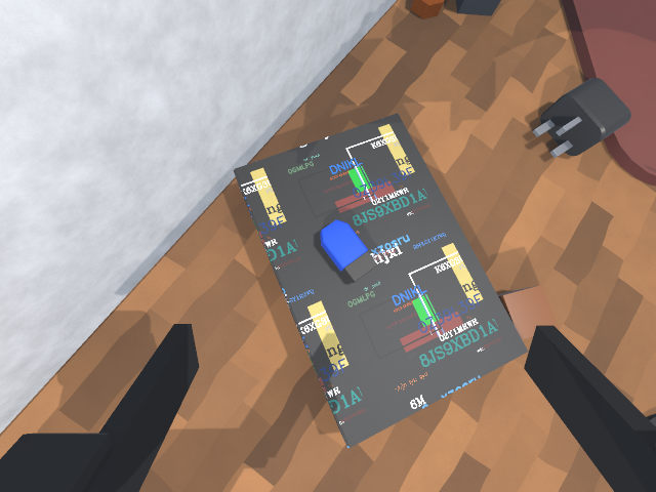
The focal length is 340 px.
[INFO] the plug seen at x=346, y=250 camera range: 0.2 m
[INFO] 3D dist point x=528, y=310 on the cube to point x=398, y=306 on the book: 0.09 m
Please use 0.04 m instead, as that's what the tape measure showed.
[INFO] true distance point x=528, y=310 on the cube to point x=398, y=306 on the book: 0.04 m
